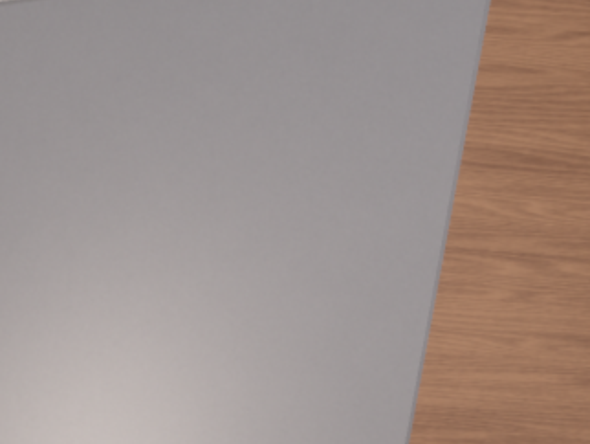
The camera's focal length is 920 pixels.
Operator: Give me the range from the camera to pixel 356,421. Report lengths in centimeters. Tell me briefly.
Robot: The scene depth at pixel 356,421 is 33.4 cm.
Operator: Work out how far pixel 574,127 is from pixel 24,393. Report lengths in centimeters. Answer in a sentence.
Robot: Taking depth into account, pixel 574,127 and pixel 24,393 are 95.6 cm apart.
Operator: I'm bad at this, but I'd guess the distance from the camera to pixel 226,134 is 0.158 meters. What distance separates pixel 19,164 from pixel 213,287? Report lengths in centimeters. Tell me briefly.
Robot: The 3D distance between pixel 19,164 and pixel 213,287 comes to 7.6 cm.
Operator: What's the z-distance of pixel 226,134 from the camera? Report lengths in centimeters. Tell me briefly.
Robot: The z-distance from the camera to pixel 226,134 is 29 cm.
